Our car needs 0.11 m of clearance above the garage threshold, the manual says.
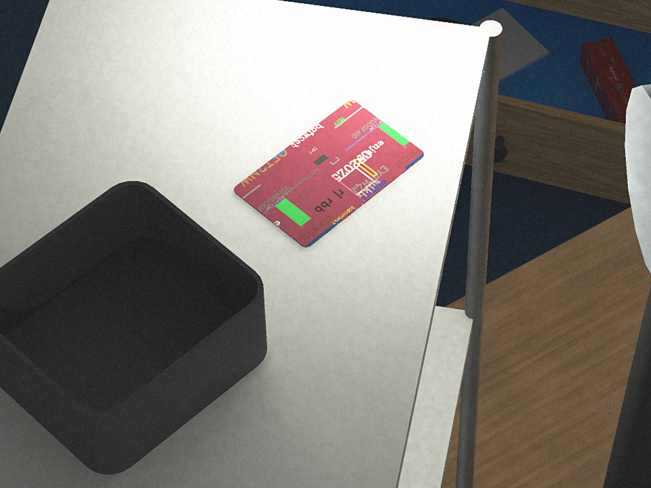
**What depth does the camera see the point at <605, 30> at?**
2.921 m.

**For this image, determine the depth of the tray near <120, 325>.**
1.116 m.

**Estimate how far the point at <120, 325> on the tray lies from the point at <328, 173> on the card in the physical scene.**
0.139 m.

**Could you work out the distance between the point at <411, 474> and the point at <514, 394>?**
0.366 m.

